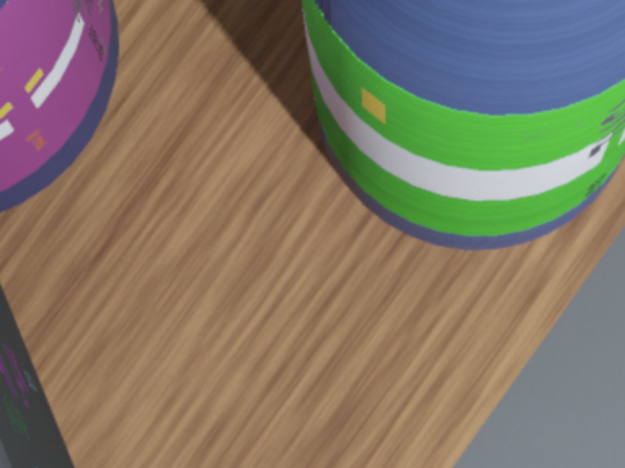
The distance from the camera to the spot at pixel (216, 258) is 43.9 centimetres.
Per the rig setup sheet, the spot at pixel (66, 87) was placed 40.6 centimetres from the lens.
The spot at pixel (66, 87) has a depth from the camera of 40.6 centimetres.
